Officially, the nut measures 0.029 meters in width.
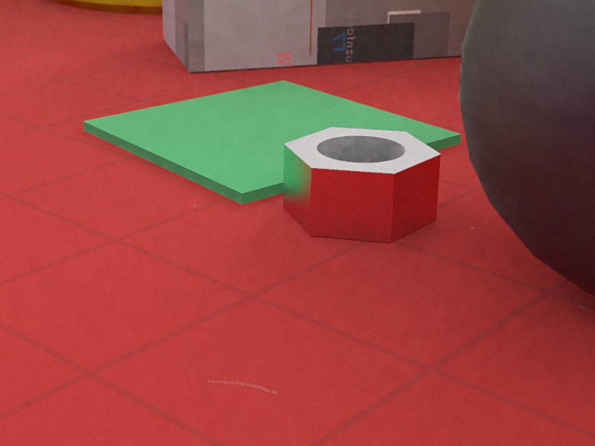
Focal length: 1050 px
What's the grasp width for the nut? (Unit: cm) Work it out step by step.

True span ≈ 2.9 cm (from the question)
No estimate is needed, so the answer is 2.9 cm.
